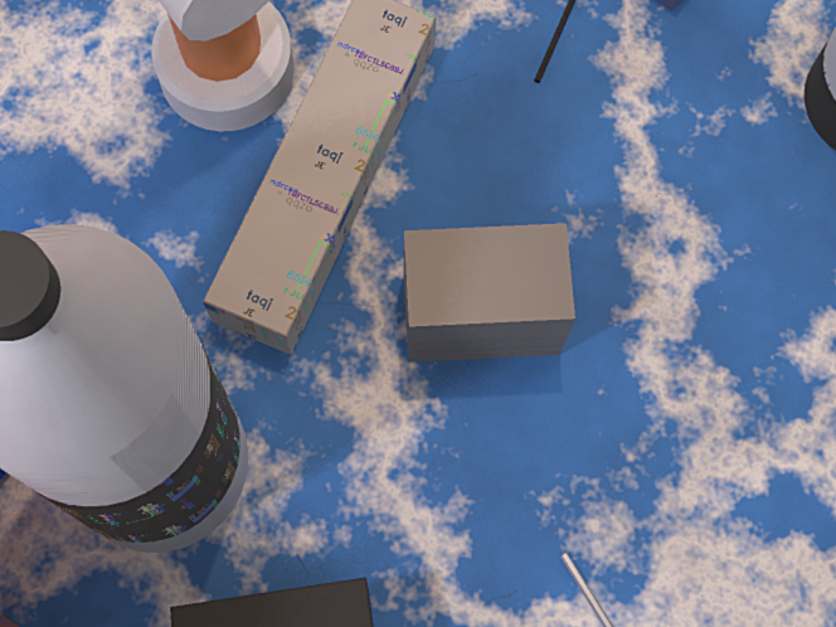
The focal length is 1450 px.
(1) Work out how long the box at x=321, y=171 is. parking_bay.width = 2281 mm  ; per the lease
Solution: ~193 mm
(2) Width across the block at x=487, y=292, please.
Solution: ~79 mm
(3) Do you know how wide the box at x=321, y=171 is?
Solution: ~50 mm
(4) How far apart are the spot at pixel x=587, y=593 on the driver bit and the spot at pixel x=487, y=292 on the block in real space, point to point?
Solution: ~154 mm
